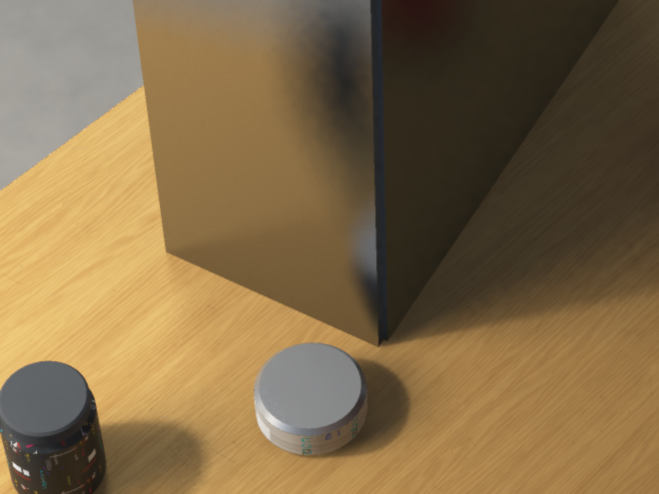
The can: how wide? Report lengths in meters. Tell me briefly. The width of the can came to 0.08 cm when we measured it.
It looks closer to 0.08 meters, so I'd double-check that 0.08 cm.
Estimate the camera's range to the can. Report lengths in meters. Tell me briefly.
Roughly 1.82 meters.
